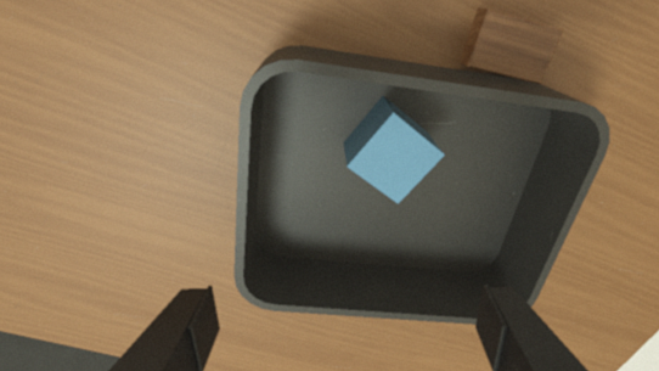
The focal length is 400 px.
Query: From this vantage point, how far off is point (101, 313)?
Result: around 30.3 centimetres
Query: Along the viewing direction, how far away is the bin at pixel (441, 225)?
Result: around 27.3 centimetres
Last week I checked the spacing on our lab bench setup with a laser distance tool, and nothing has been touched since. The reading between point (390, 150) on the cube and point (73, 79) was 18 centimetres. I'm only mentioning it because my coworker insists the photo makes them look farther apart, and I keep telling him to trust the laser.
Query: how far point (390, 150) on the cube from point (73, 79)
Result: 18 centimetres
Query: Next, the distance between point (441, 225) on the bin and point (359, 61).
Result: around 13.3 centimetres
